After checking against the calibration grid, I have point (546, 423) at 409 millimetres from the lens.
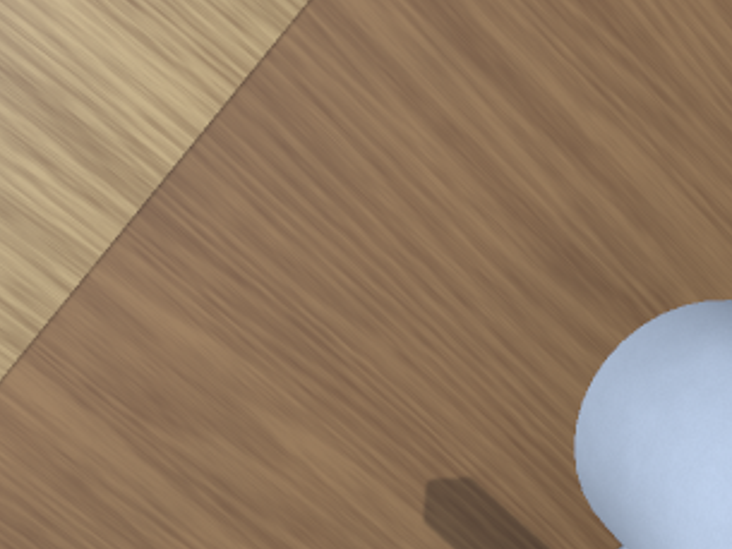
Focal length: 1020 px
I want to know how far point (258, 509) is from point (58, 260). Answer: Approximately 123 millimetres
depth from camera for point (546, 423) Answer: 409 millimetres
